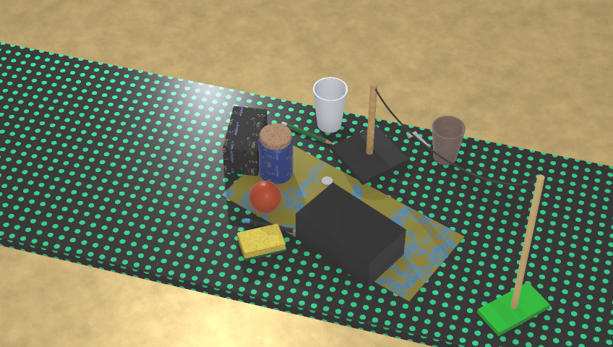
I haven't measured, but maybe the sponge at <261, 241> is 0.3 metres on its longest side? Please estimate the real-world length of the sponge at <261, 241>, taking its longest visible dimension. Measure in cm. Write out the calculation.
Distance from the camera ≈ 257.4 cm
Edges: (239, 247), (282, 237)
Span in pixels = √((282 - 239)² + (247 - 237)²) = 44 px
Focal length ≈ 1300 px
Real span = distance from the camera × span in pixels / focal length = 257.4 × 44 / 1300 = 8.7 cm
